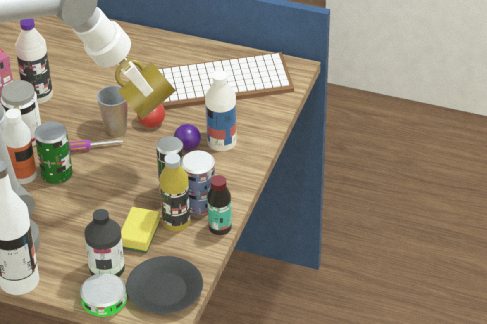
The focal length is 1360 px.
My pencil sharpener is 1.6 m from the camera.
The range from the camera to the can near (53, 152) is 2.74 m.
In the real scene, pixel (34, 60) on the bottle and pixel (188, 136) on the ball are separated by 0.38 m, point to point.
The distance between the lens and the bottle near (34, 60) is 2.91 m.
